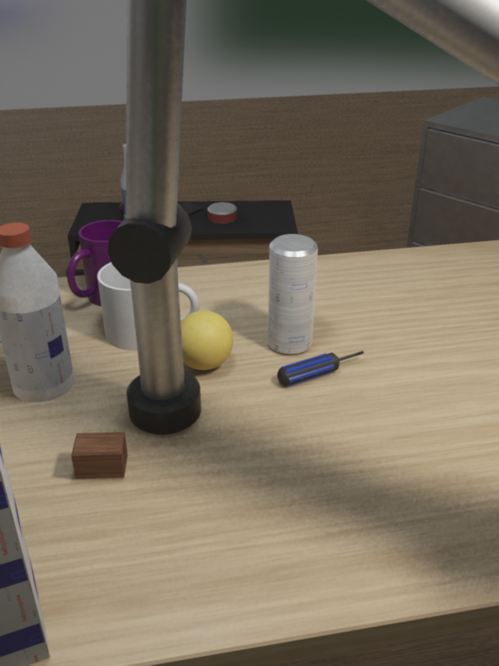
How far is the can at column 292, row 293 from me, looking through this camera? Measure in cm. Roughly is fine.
~76 centimetres
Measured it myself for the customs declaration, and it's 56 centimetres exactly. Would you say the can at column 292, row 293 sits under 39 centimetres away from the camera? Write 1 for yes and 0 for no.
0
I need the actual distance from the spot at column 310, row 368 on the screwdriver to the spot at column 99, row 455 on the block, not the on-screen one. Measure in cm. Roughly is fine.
~19 centimetres
